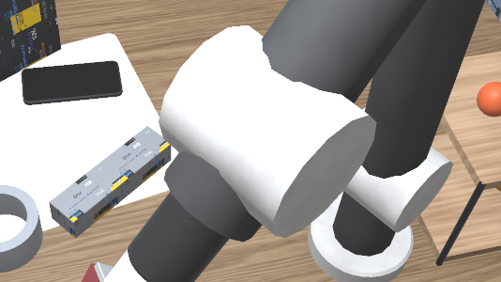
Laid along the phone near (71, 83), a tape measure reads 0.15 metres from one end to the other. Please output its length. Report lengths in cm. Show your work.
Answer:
True span = 15.0 cm, as given
Answer: 15.0 cm
